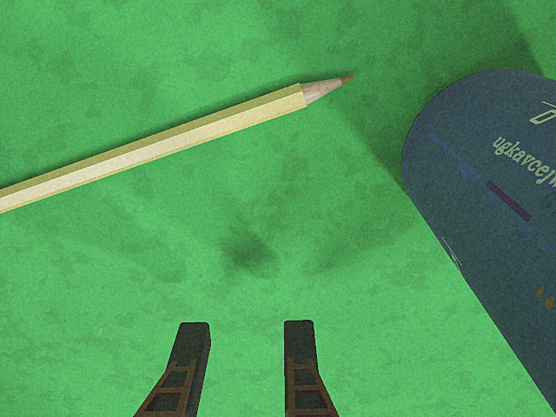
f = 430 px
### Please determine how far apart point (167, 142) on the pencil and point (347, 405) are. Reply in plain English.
Looks like 14.1 cm.

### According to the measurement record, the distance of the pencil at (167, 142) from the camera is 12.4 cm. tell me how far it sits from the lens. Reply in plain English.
The depth is 12.4 cm.

